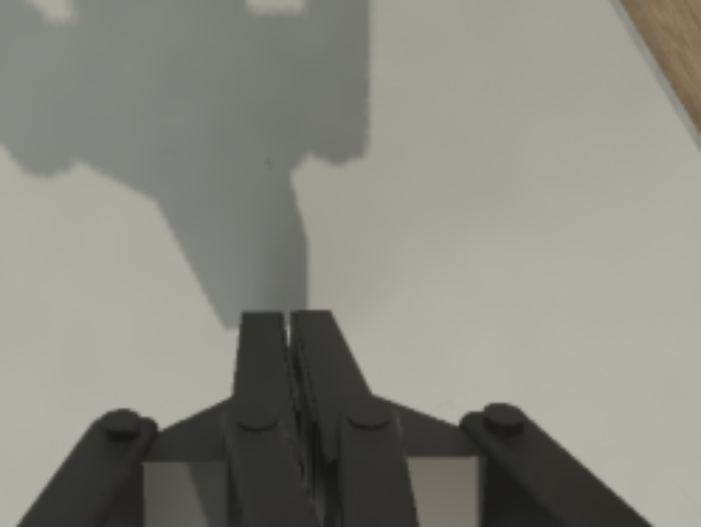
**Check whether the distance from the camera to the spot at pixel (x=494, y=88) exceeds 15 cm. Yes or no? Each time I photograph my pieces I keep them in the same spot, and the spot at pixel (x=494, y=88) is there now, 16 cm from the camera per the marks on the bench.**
yes

